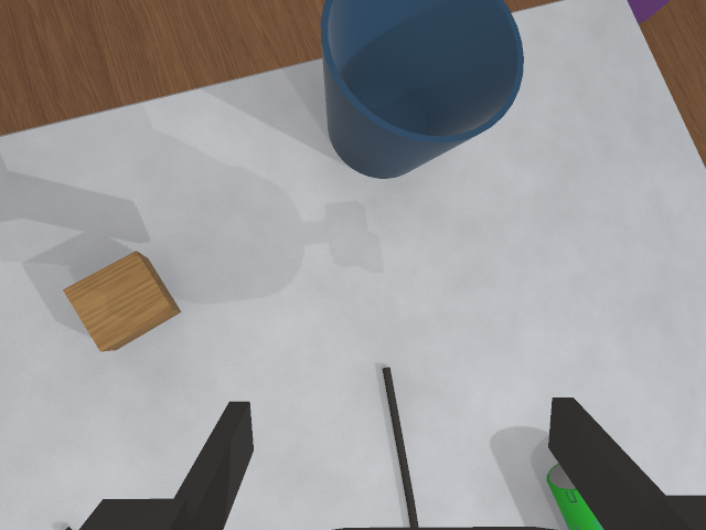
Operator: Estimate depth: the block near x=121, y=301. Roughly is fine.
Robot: 20 centimetres
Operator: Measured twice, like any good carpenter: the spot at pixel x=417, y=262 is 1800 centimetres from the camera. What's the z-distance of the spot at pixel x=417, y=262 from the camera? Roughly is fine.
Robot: I think there's been a mix-up: it looks like 25 centimetres, not 1800 centimetres.
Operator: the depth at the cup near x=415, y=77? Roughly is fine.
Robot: 25 centimetres
